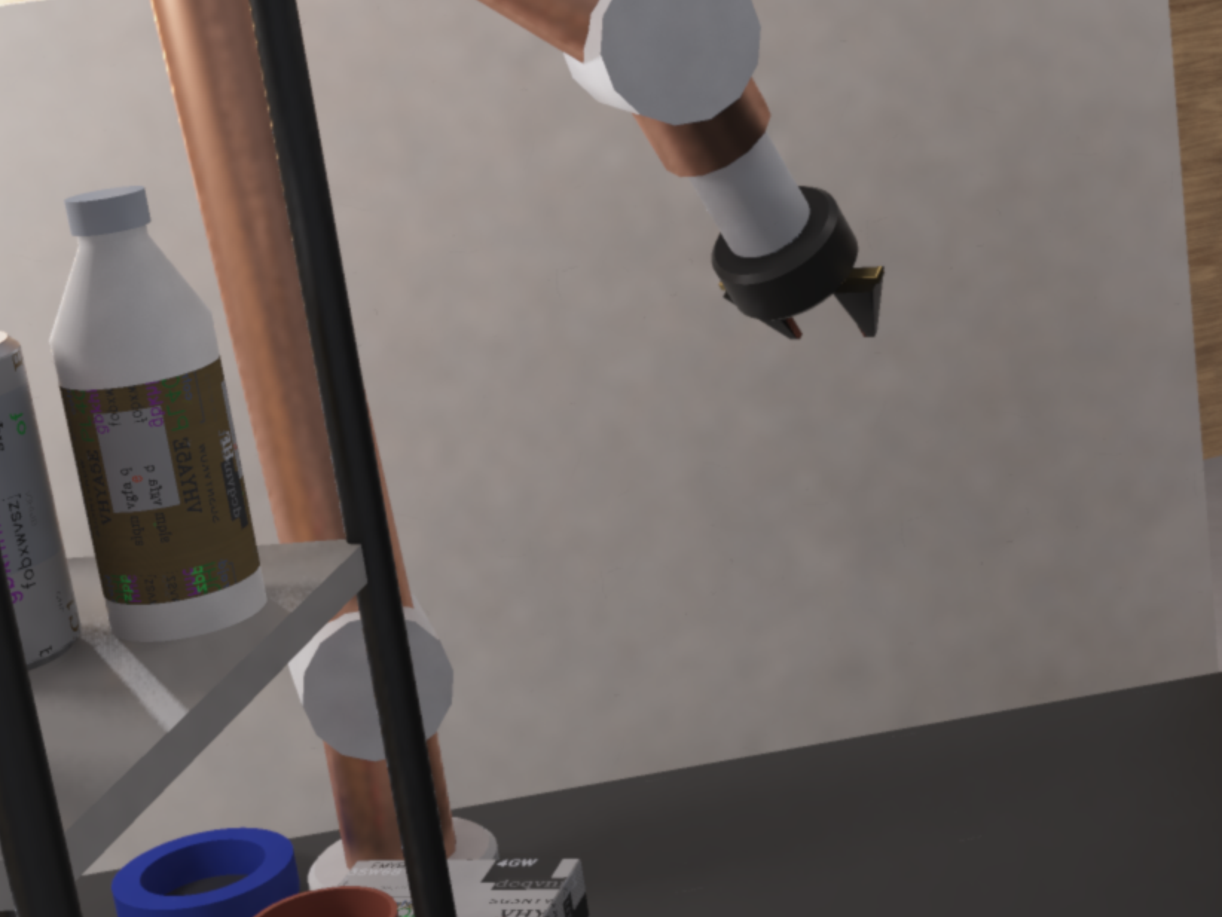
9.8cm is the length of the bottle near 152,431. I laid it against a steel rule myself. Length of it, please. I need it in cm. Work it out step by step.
Physical size ≈ 9.8 cm, as given
There's nothing to calculate: the length is 9.8 cm.
